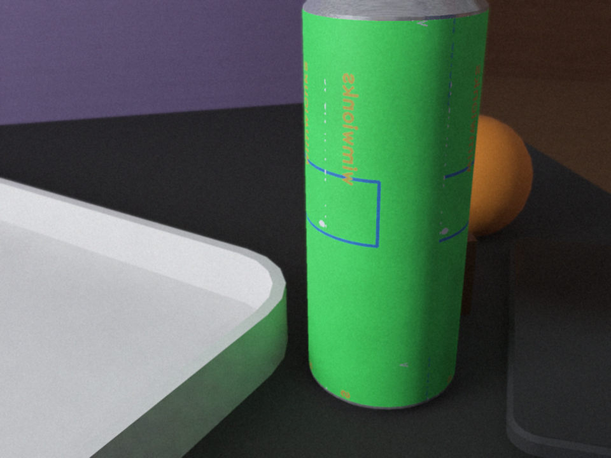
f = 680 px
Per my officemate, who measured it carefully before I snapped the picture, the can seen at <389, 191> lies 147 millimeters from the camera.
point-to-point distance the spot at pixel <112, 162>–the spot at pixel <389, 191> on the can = 240 millimeters
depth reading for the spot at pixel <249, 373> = 181 millimeters
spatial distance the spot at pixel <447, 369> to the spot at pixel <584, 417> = 34 millimeters
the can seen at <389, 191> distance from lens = 147 millimeters
